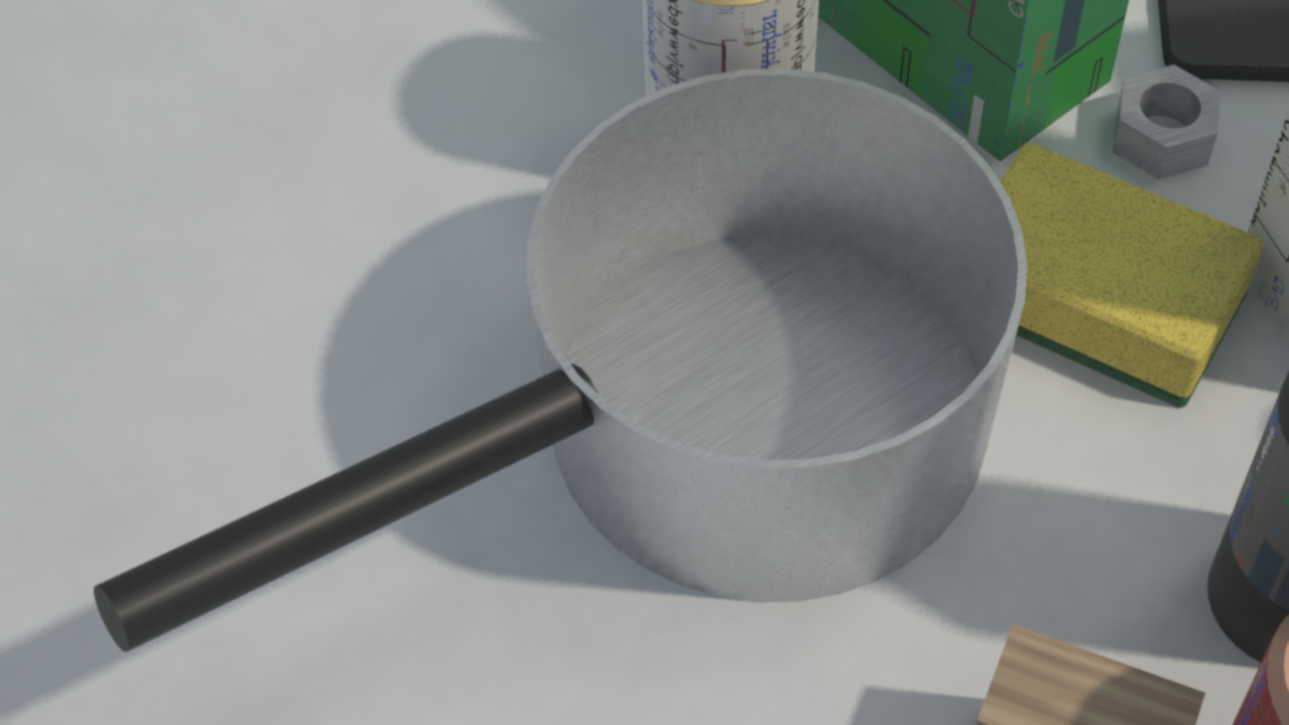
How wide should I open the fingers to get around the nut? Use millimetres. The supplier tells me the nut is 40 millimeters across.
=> 40 millimeters
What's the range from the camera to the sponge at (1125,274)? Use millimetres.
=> ~803 millimeters
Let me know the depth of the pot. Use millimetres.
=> ~829 millimeters
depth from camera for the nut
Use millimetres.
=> ~883 millimeters
